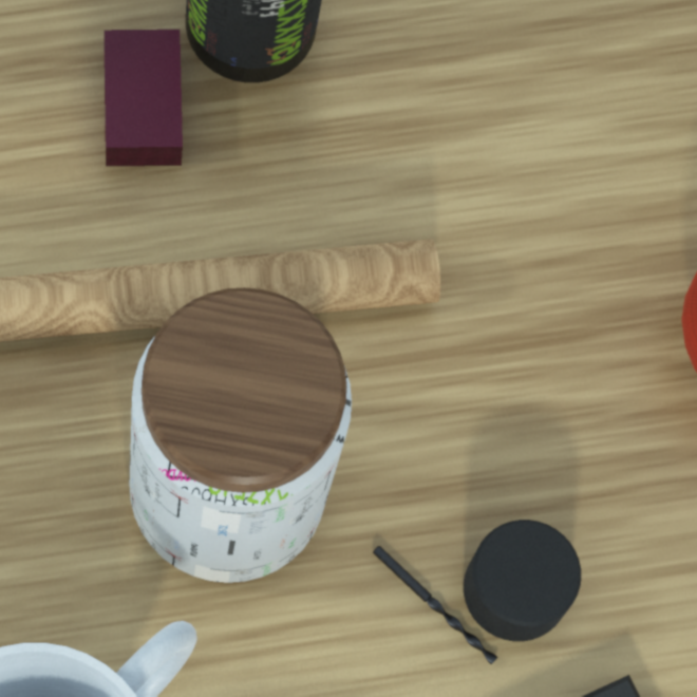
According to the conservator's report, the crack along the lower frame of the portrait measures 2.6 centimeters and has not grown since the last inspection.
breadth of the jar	7.3 centimeters
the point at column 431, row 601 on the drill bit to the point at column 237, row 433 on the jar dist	16.4 centimeters
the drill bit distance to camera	105.4 centimeters
